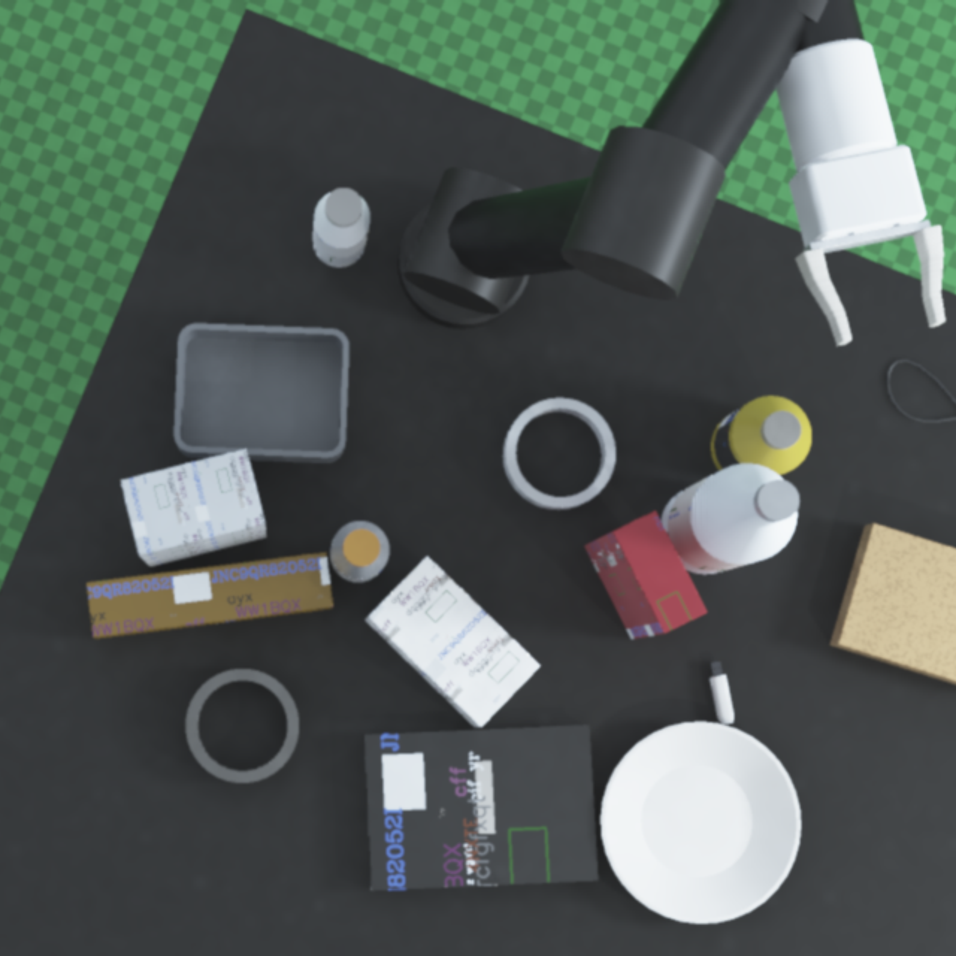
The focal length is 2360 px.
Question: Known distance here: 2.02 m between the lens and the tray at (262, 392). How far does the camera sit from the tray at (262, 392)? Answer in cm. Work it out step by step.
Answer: Distance = 202.0 cm, as given
No estimate is needed, so the answer is 202.0 cm.
